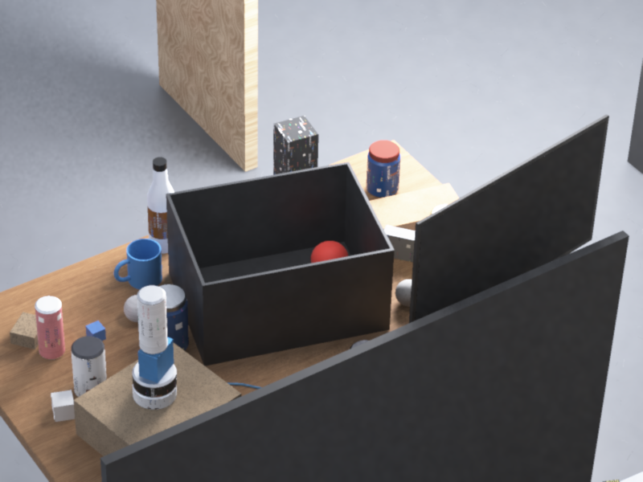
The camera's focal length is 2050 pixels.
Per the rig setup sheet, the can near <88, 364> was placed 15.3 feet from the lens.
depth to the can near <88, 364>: 15.3 feet
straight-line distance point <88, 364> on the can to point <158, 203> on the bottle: 1.8 feet
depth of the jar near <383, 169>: 17.3 feet
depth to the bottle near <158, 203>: 16.5 feet
